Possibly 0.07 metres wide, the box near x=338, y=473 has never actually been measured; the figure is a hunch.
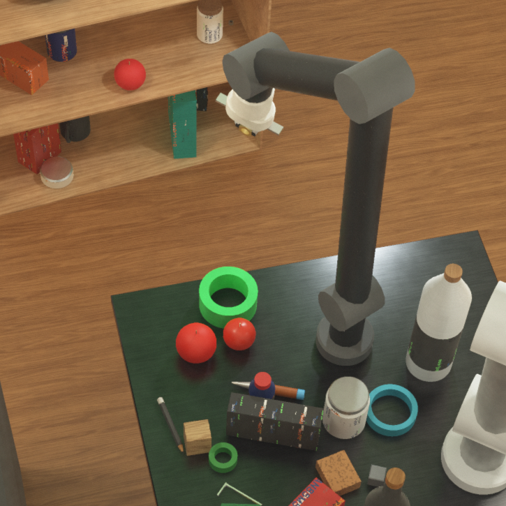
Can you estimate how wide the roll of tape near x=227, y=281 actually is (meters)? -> 0.11
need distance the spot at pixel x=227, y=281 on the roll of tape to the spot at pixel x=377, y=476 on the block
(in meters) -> 0.5
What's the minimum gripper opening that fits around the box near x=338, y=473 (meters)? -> 0.06
